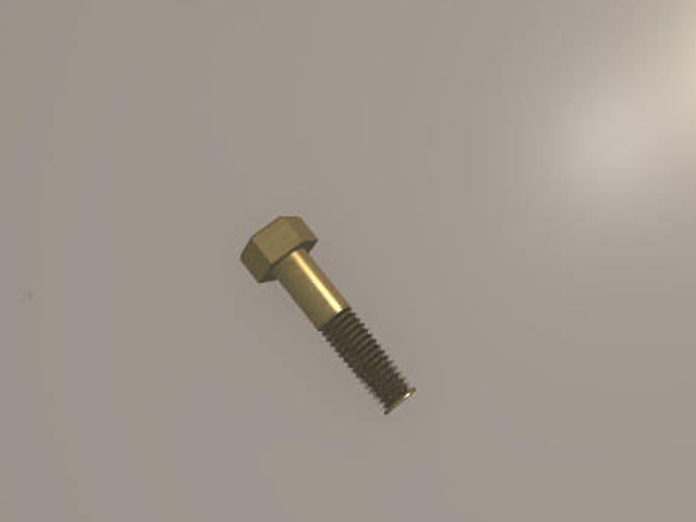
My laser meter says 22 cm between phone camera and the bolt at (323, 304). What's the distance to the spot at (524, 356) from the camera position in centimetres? 23.3 cm from the camera.
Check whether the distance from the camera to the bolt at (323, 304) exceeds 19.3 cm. Yes
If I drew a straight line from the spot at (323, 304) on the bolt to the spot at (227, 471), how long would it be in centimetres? Straight line: 5.6 cm.
